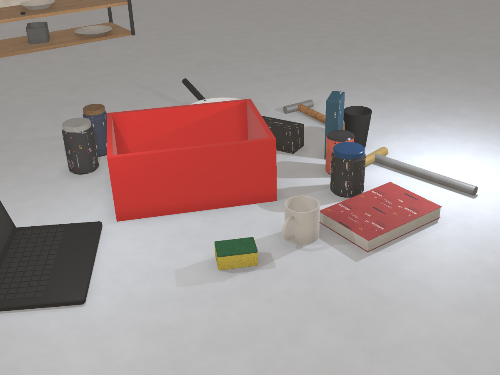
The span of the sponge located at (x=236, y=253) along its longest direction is 0.09 metres.
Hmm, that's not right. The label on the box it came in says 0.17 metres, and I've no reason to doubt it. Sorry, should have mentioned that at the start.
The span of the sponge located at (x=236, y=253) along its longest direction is 0.17 metres.
